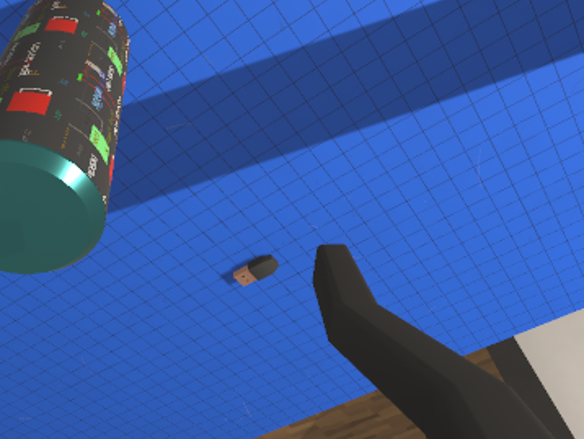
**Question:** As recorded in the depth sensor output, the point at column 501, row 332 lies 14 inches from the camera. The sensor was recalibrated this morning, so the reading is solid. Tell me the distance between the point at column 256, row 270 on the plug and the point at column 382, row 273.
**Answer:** 2.7 inches

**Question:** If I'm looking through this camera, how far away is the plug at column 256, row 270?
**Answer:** 11 inches

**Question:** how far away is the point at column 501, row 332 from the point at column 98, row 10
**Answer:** 11.5 inches

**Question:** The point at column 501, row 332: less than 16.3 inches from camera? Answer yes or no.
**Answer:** yes

